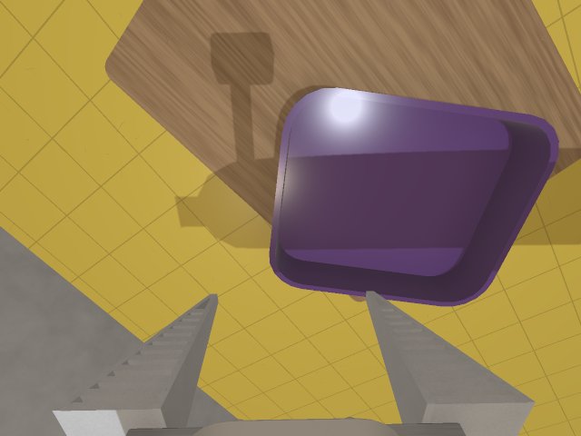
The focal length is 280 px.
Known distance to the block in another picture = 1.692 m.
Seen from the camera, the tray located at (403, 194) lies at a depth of 0.252 m.
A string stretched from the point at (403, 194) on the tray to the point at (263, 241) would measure 0.142 m.
